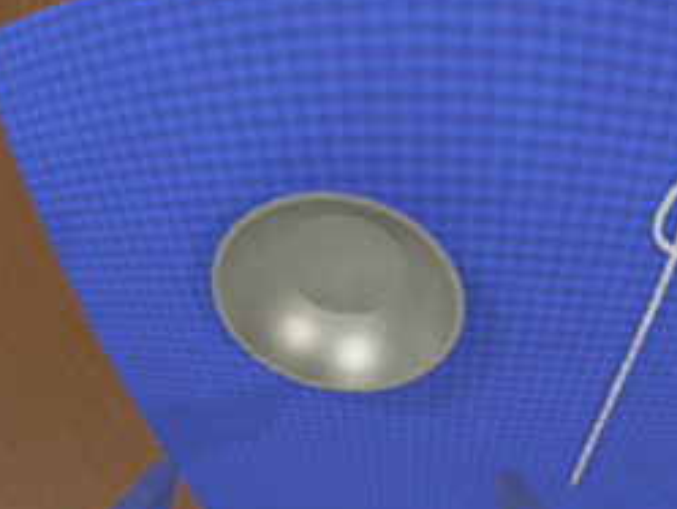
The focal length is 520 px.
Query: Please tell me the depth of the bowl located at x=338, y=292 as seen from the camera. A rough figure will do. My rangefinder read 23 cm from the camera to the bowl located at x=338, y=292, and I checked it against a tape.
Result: It's 23 cm away.
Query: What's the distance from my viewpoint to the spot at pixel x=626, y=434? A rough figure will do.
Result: Depth: 26 cm.
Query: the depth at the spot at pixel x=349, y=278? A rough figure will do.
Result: It's 22 cm away.
